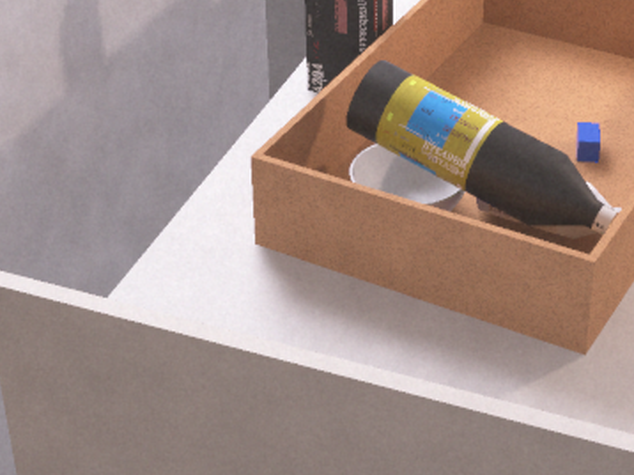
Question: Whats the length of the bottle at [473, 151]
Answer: 0.31 meters

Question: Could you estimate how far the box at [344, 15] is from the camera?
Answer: 1.95 meters

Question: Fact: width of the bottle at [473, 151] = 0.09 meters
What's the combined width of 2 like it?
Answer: 0.18 meters

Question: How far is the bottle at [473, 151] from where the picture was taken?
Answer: 1.74 meters

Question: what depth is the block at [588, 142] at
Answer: 1.94 meters

